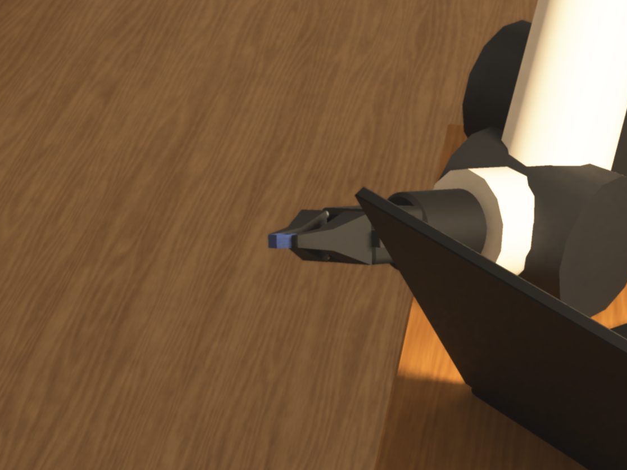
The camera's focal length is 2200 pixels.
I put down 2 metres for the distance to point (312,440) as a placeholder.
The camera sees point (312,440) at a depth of 2.9 metres.
